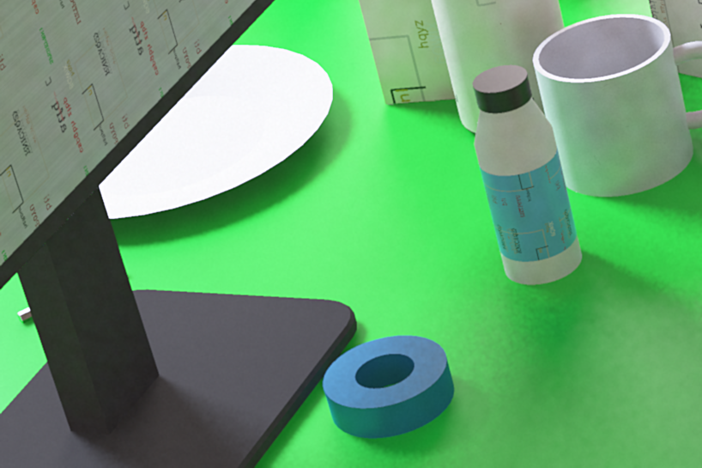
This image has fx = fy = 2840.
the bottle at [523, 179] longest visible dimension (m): 0.12
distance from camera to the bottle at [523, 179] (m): 1.53
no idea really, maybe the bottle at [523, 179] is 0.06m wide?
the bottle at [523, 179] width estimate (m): 0.04
